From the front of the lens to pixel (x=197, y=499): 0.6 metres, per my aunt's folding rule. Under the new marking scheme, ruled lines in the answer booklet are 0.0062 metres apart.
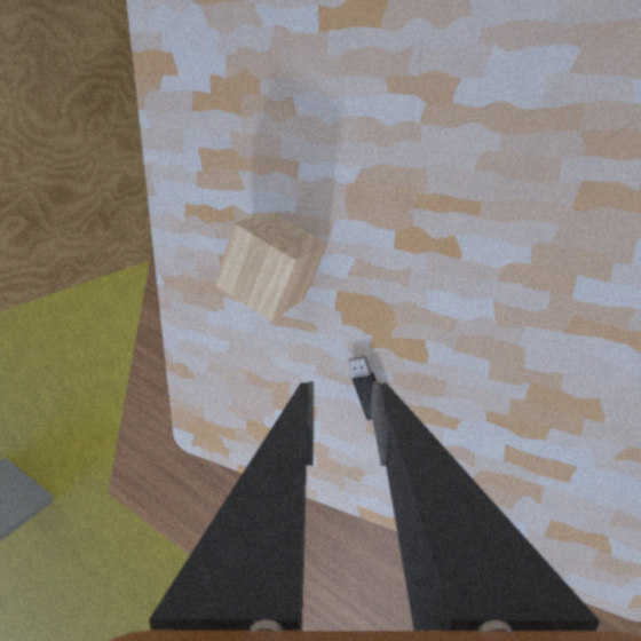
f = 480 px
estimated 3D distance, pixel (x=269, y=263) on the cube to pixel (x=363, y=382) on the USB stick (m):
0.13
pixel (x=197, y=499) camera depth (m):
0.6
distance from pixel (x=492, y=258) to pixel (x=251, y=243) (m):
0.18
